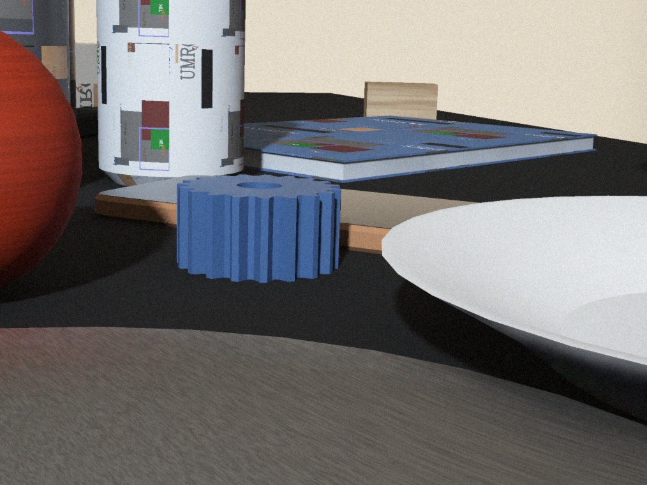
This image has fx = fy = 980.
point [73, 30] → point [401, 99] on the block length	32.2 cm
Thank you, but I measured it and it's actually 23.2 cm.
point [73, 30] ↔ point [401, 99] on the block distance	23.2 cm
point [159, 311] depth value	16.5 cm
